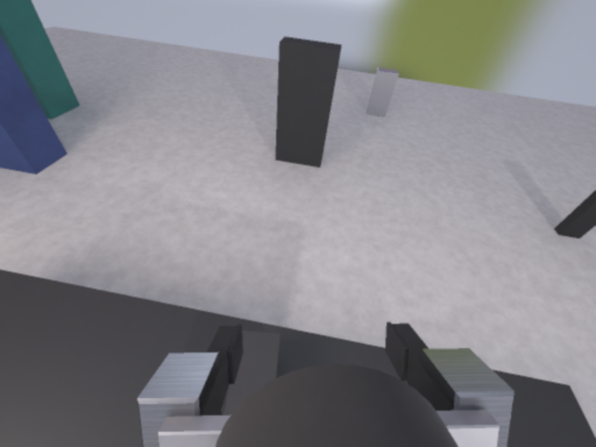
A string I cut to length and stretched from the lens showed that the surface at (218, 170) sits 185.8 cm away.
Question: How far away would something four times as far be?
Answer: 743.2 cm

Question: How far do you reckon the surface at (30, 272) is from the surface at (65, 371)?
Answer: 112.2 cm

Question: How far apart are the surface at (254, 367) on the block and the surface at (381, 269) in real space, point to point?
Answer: 111.1 cm

